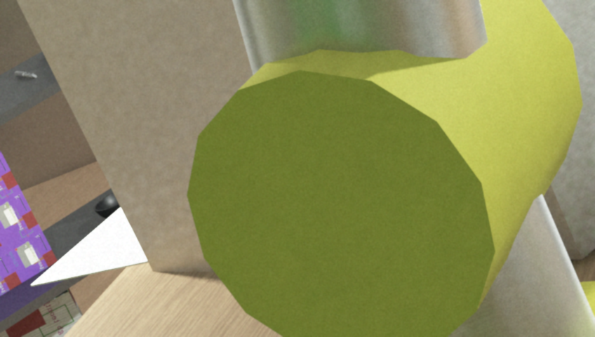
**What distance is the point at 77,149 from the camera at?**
approx. 424.2 centimetres

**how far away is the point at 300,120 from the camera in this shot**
approx. 51.8 centimetres

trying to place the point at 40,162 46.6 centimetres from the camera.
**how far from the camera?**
approx. 426.8 centimetres

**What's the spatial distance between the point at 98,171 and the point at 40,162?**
approx. 20.7 centimetres

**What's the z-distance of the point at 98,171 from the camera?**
approx. 413.8 centimetres

